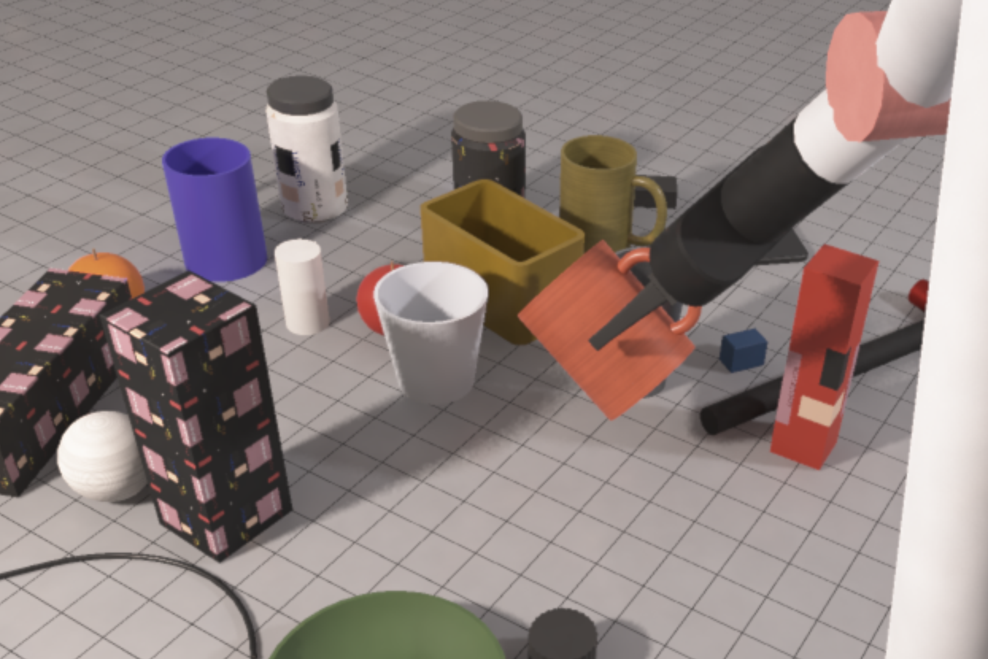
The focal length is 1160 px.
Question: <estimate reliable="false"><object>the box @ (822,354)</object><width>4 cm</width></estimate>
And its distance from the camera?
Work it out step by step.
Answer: True size: about 5.0 cm
Opposite edges: (788, 349), (853, 364)
Apparent size = sqrt((853 - 788)^2 + (364 - 349)^2) = 67 px
Distance from the camera = focal length * true size / apparent size = 1160 * 5.0 / 67 = 86.6 cm
